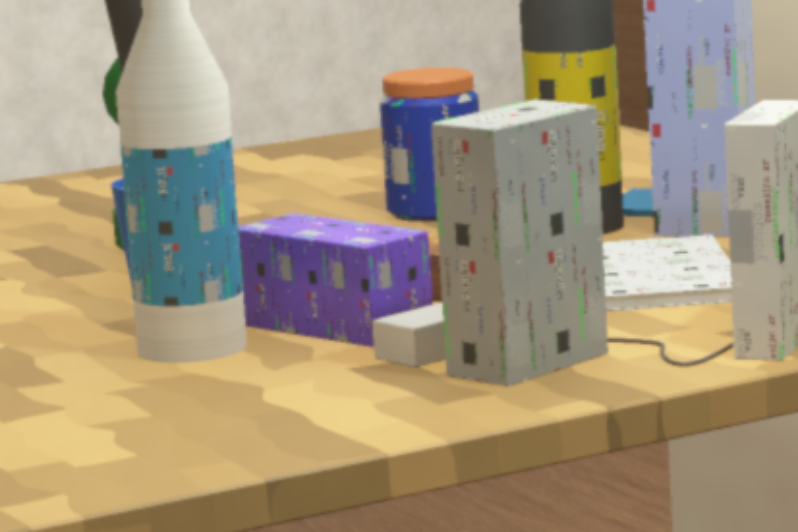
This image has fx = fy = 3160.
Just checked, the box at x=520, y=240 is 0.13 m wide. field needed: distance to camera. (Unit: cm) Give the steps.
Physical span = 13.0 cm (from the question)
Endpoints: (438, 248), (600, 238)
Apparent span = √((600 − 438)² + (248 − 238)²) = 162 px
Depth = focal length × physical span / apparent span = 3160 × 13.0 / 162 = 253.6 cm
